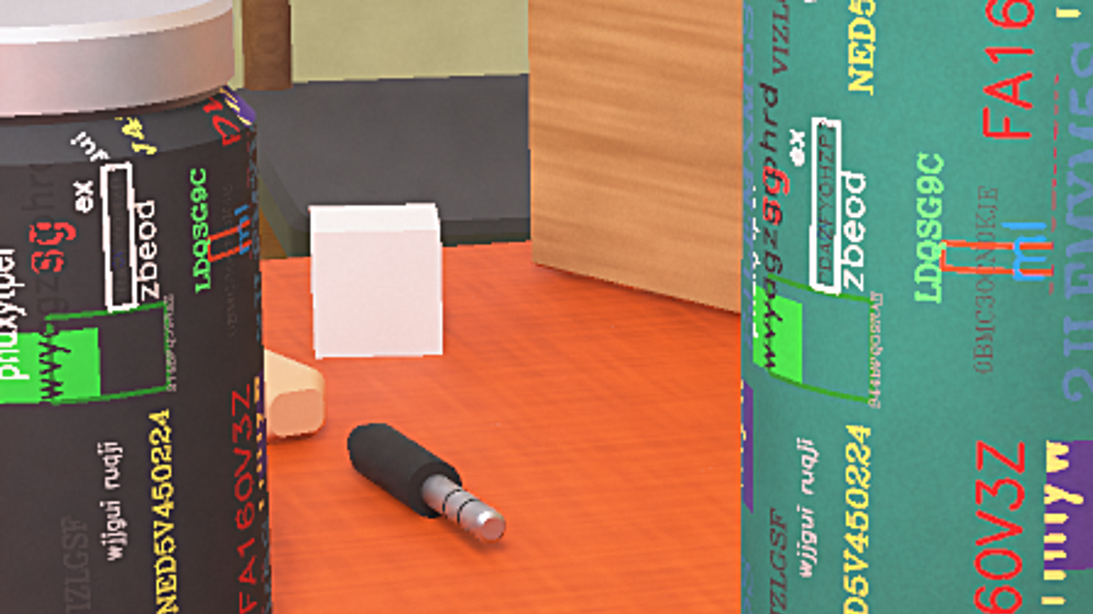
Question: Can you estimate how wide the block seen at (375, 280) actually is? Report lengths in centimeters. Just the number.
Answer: 2.8

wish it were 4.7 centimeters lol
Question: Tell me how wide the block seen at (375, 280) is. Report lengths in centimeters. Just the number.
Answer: 2.8

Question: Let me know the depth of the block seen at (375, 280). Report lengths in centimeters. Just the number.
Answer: 91.3

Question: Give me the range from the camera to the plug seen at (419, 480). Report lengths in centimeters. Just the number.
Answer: 78.7

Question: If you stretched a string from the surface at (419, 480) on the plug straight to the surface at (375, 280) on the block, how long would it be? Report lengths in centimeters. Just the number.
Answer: 13.6

